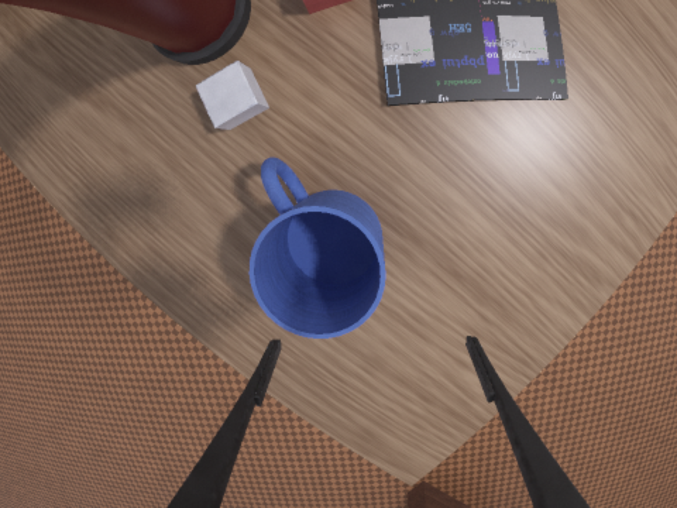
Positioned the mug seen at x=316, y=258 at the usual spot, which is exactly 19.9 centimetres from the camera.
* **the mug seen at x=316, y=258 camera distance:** 19.9 centimetres
